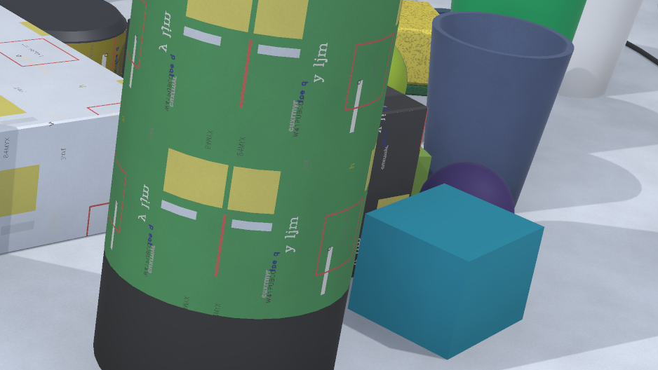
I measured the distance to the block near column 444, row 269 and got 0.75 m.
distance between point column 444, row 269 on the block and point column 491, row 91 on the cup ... 0.183 m
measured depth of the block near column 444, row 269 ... 0.75 m
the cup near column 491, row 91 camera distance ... 0.899 m
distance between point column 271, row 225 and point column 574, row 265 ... 0.311 m
